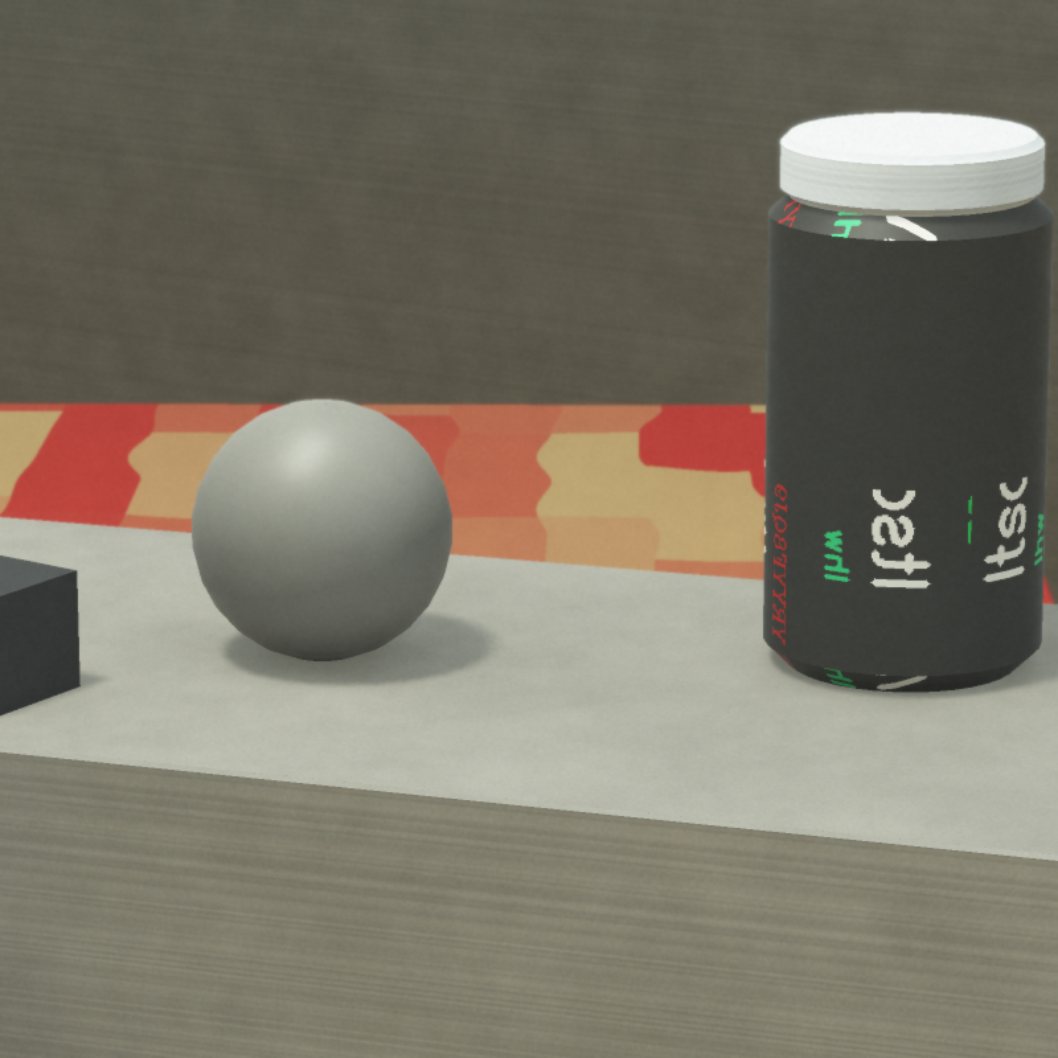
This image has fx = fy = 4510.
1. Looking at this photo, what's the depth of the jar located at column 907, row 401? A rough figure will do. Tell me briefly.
110 cm or so.
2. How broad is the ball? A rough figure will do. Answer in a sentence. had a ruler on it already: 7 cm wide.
No need to estimate: it's 7 cm.
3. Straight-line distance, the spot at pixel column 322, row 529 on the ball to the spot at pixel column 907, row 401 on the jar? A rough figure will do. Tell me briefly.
16 cm
